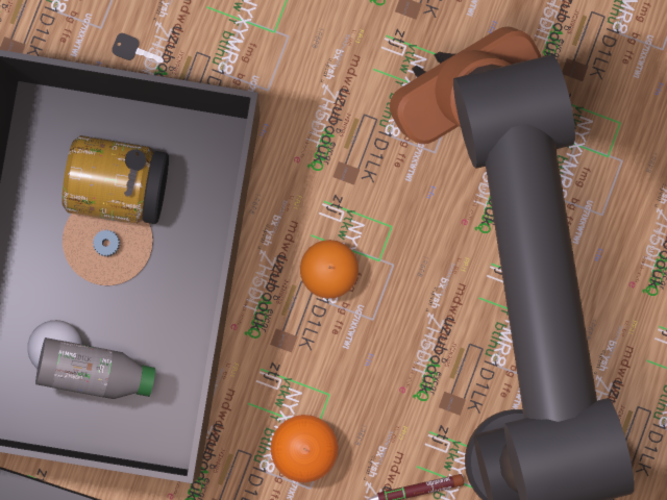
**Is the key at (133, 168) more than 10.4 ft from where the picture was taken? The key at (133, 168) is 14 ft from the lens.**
Yes.

